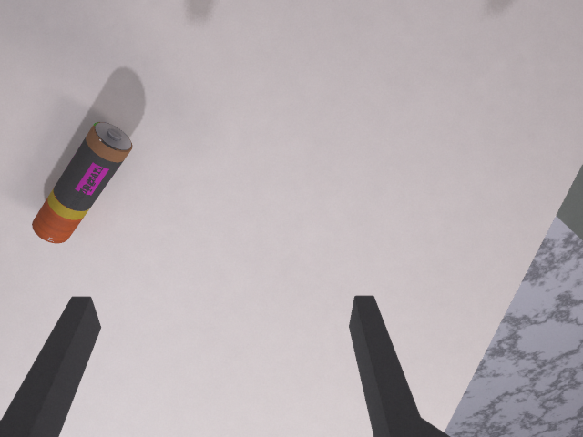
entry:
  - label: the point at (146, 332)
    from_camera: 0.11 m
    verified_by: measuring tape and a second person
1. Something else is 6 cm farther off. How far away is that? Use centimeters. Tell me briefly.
That would be 17 cm.
